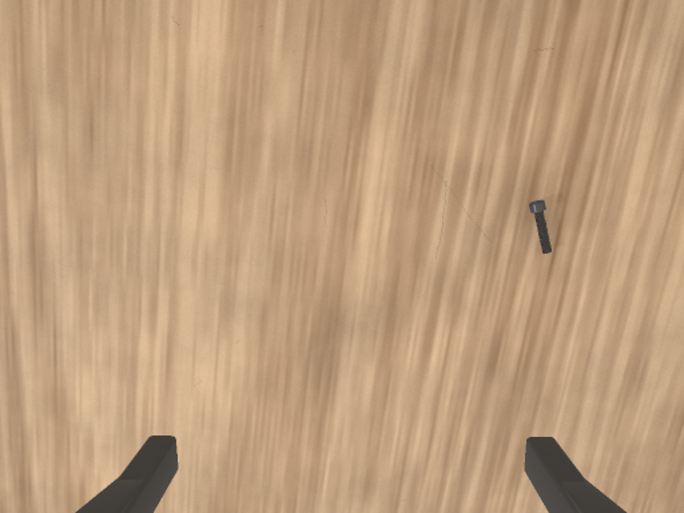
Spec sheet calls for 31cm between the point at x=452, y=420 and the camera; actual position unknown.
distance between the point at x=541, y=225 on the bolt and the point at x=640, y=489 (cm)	18
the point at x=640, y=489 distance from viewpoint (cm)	28
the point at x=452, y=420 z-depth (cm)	27
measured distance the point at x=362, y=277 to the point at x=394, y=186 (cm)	5
